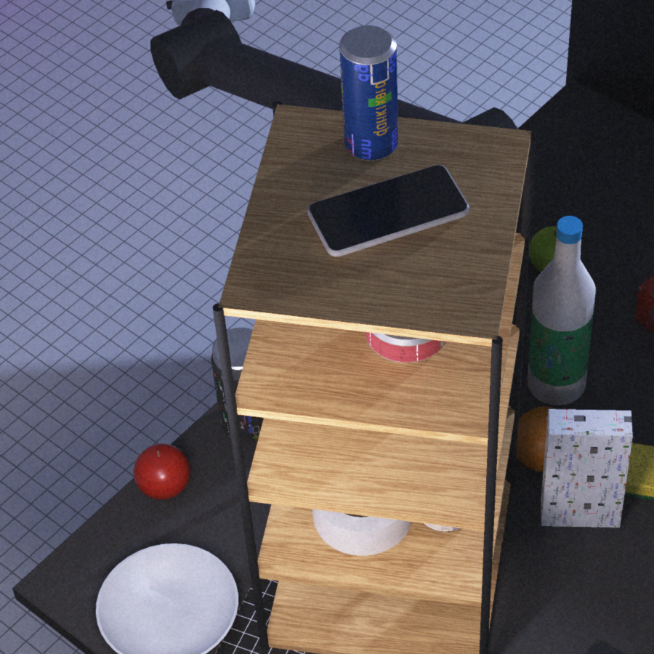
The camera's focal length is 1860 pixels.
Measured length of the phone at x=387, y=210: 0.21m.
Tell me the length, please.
0.21m
